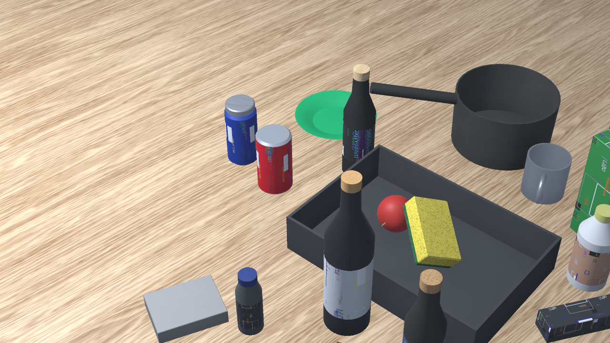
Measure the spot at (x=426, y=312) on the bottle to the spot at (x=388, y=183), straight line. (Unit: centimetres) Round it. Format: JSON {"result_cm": 50}
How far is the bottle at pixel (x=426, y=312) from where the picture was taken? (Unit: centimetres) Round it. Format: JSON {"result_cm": 123}
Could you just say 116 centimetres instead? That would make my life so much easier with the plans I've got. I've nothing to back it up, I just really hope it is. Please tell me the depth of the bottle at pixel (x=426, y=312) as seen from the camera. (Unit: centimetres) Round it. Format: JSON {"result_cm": 123}
